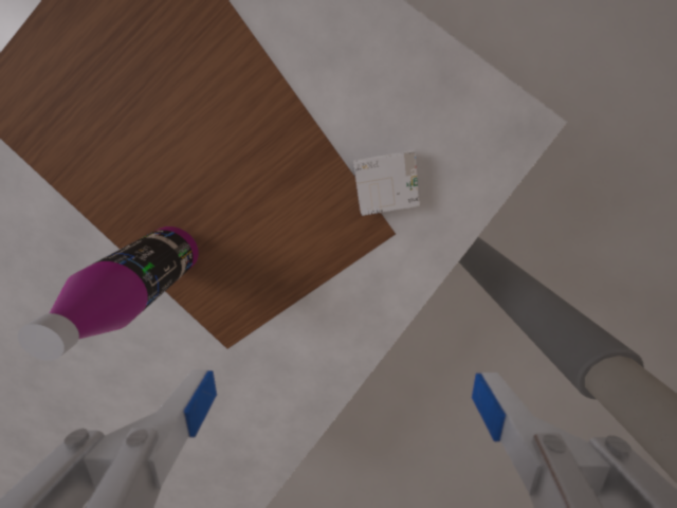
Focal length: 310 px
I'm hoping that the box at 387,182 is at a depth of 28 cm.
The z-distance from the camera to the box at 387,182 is 32.5 cm.
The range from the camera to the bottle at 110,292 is 24.6 cm.
